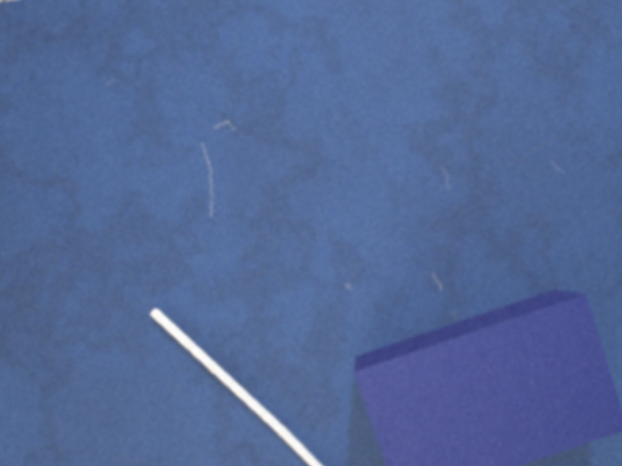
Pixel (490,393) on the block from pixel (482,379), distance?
Approximately 0.2 in
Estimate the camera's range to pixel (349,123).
Approximately 9.5 in
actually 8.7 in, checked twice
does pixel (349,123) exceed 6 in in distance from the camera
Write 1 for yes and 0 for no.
1
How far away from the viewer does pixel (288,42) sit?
Approximately 8.9 in
